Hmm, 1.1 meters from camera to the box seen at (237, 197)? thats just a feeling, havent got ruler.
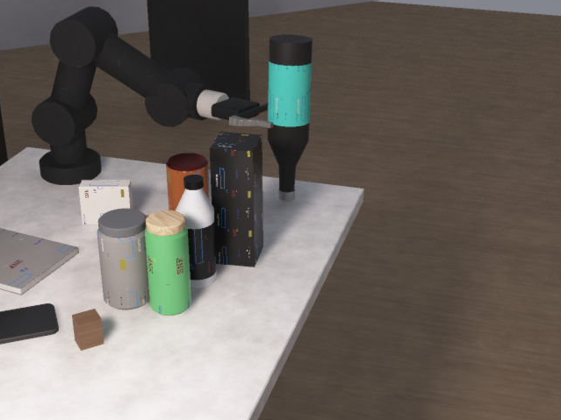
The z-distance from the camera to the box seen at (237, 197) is 1.45 meters.
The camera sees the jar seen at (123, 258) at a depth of 1.34 meters.
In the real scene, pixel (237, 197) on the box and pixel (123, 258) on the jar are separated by 0.21 meters, point to point.
